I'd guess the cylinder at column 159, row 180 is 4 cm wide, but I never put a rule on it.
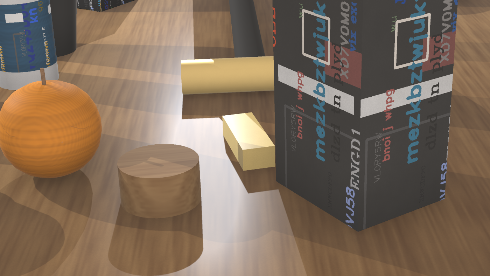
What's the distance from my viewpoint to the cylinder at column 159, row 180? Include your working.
Physical size ≈ 4.6 cm
Endpoints: (119, 183), (200, 178)
Size in pixels = √((200 − 119)² + (183 − 178)²) = 81 px
Focal length ≈ 850 px
Distance = focal length × physical size ÷ size in pixels = 850 × 4.6 ÷ 81 = 48.3 cm
